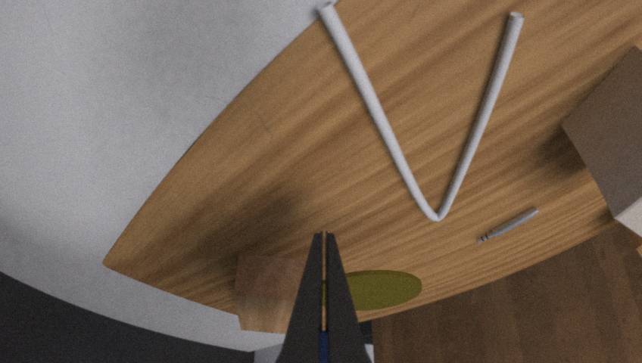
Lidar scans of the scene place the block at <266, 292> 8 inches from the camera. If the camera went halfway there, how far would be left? 4 inches
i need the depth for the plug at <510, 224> approx. 7.1 inches
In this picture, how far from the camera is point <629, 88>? approx. 3.3 inches
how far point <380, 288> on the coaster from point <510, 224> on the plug approx. 4.9 inches
